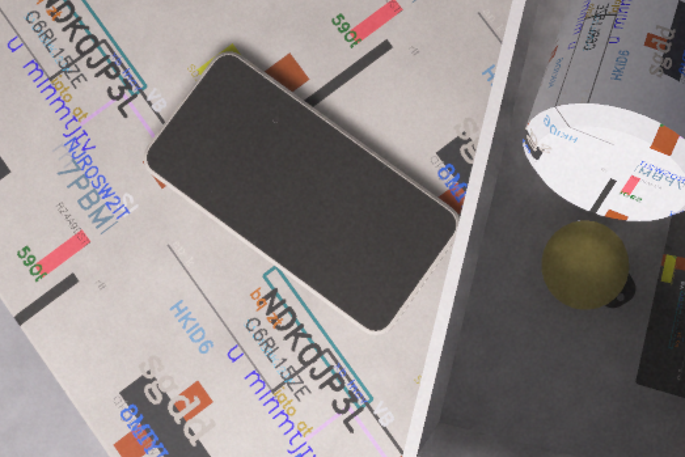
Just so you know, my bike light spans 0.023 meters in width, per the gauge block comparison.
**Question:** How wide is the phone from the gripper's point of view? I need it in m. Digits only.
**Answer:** 0.074

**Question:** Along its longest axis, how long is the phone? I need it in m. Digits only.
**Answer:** 0.155

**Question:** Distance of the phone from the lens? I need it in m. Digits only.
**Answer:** 0.801

